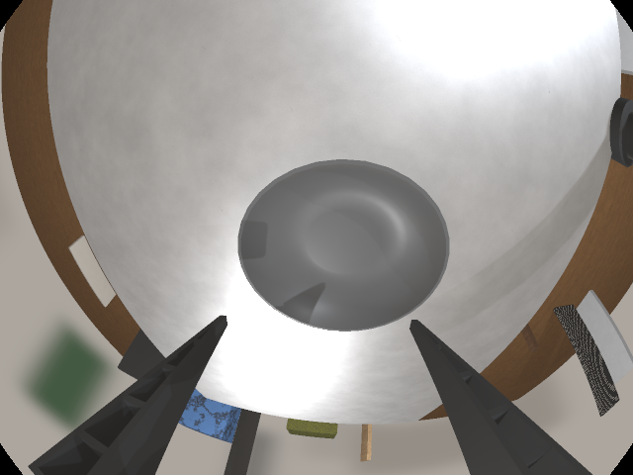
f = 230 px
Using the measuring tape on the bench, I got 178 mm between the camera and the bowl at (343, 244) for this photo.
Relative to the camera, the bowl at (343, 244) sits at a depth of 178 mm.
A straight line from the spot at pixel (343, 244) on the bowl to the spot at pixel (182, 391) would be 146 mm long.
